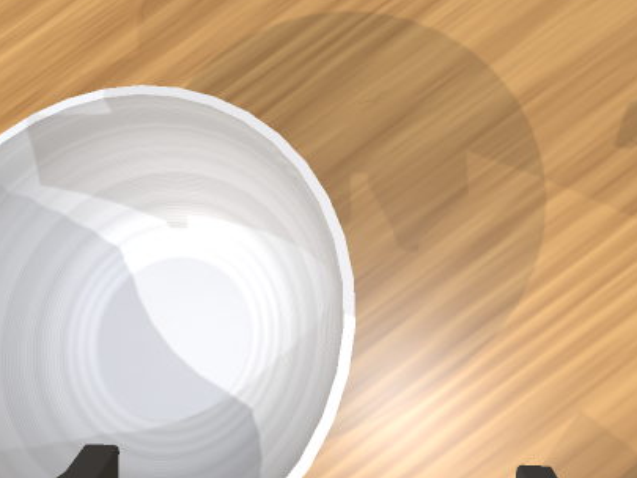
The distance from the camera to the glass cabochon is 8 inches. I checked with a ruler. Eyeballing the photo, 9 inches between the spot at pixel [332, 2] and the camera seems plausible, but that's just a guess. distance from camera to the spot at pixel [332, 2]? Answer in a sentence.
Measured from the camera, the spot at pixel [332, 2] is 11 inches away.
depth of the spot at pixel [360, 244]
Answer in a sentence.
Measured from the camera, the spot at pixel [360, 244] is 10 inches away.
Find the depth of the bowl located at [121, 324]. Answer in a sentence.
The z-distance from the camera to the bowl located at [121, 324] is 10 inches.
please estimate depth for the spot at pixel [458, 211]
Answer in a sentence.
The depth of the spot at pixel [458, 211] is 10 inches.
